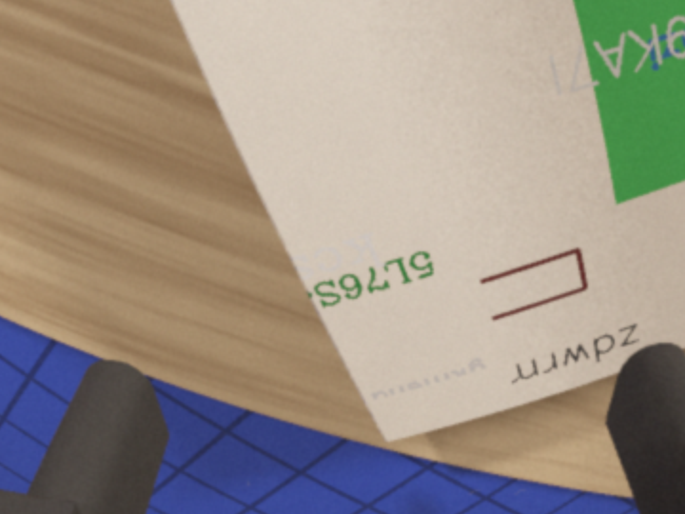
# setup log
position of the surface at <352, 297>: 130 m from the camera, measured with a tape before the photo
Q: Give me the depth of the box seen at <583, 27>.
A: roughly 101 mm
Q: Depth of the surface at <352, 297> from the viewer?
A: About 133 mm, going by the photo. Is 130 m a typo?
